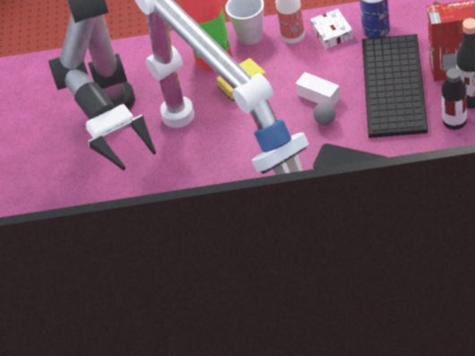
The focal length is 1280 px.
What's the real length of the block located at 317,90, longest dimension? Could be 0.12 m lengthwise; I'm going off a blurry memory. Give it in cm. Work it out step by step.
Depth ≈ 287.6 cm
Edge pixels: (297, 82), (339, 98)
Apparent size = √((339 − 297)² + (98 − 82)²) = 45 px
Physical size = depth × apparent size ÷ focal length = 287.6 × 45 ÷ 1280 = 10.1 cm
